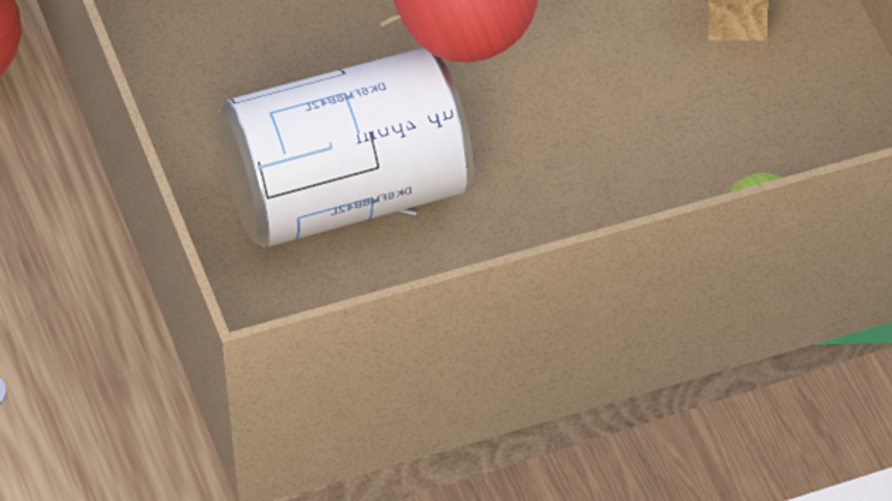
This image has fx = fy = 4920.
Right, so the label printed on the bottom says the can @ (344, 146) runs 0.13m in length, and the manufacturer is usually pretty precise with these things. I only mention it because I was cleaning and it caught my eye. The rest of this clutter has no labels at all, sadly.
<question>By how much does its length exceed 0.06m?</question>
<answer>0.07m</answer>
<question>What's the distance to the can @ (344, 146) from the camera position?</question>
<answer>Roughly 2.55m</answer>
